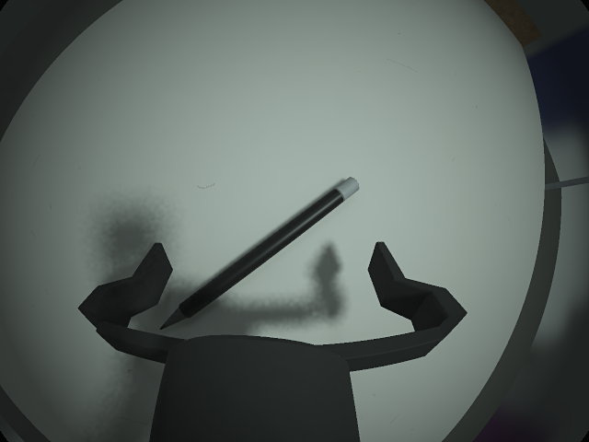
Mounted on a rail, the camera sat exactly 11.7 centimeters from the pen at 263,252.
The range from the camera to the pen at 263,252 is 11.7 centimeters.
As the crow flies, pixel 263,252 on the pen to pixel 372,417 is 17.8 centimeters.
